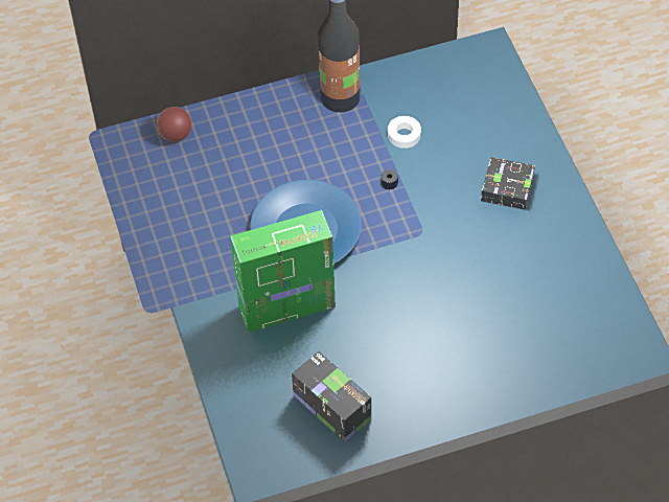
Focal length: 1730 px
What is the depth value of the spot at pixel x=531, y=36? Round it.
4.4 metres

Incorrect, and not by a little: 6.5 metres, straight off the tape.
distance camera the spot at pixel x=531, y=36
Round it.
6.5 metres

